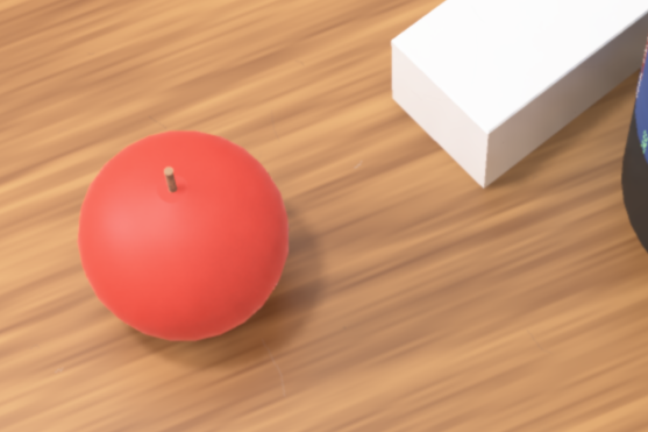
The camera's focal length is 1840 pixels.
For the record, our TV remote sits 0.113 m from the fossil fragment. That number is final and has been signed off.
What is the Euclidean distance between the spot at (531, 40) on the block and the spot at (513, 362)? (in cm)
9.4 cm
